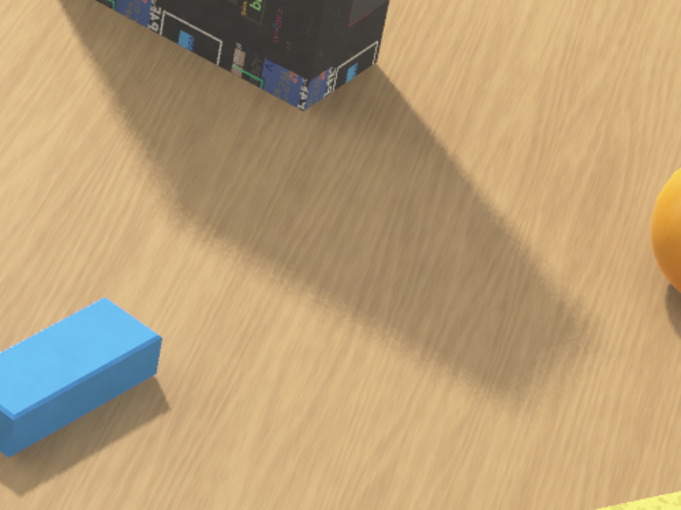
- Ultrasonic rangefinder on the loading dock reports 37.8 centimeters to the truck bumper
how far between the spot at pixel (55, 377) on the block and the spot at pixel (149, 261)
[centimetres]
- 11.4 cm
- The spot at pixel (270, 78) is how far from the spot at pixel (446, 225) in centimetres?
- 11.5 cm
